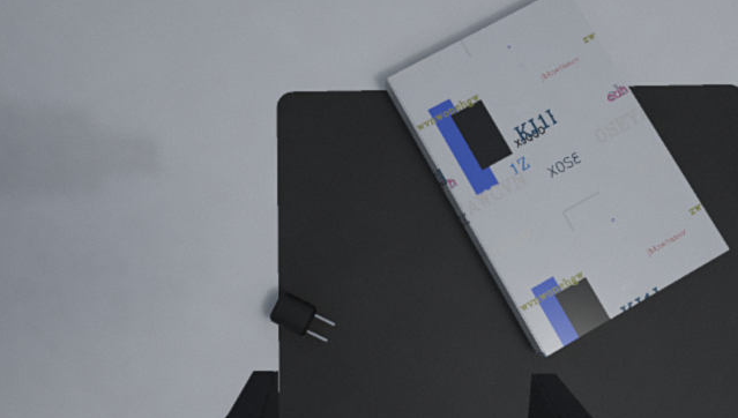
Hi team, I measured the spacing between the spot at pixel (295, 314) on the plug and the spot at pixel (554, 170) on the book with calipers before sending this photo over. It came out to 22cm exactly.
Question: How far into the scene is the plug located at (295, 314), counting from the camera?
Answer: 42.3cm

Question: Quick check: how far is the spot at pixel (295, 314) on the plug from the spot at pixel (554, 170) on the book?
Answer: 22cm

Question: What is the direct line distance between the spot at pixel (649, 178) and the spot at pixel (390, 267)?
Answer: 20.6cm

